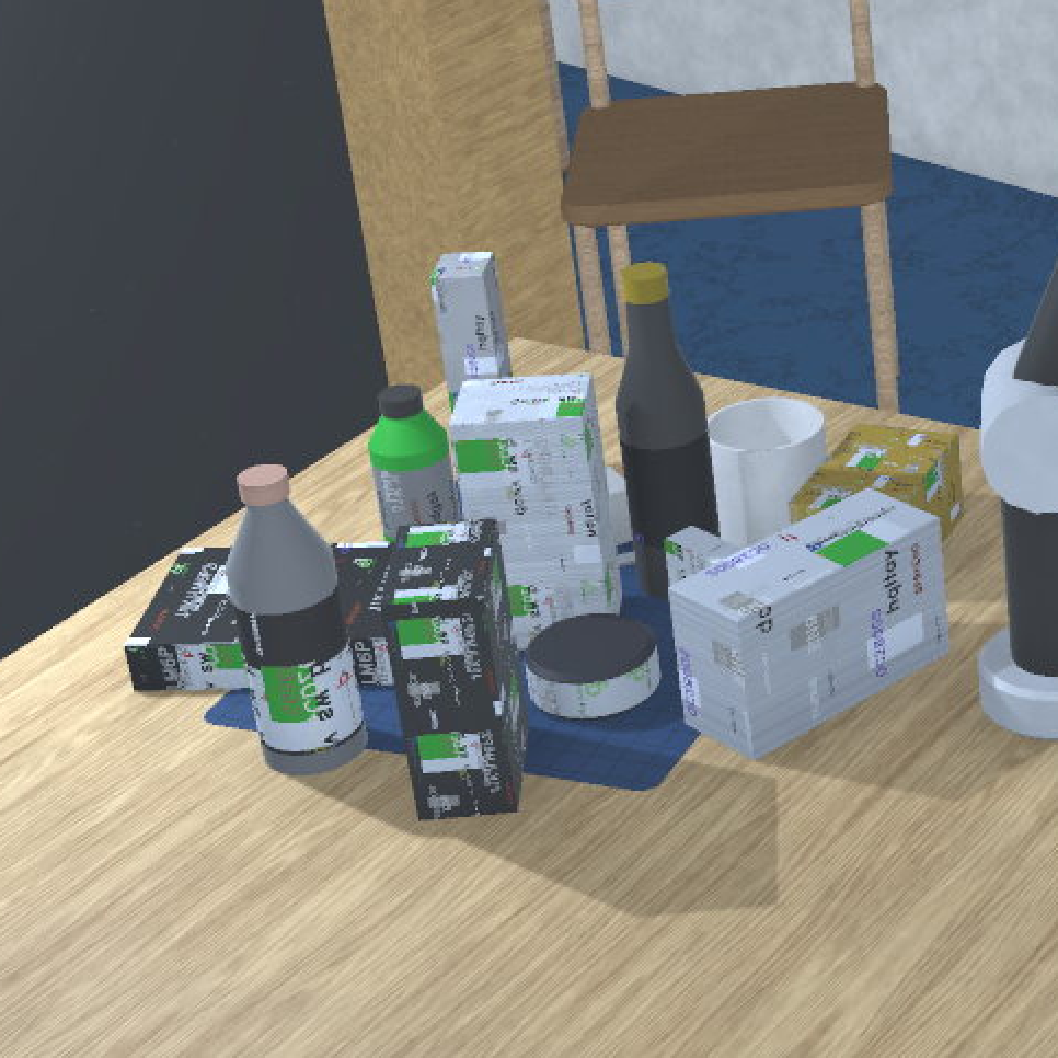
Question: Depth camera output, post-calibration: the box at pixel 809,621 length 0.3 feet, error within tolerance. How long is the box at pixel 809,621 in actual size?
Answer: 0.3 feet

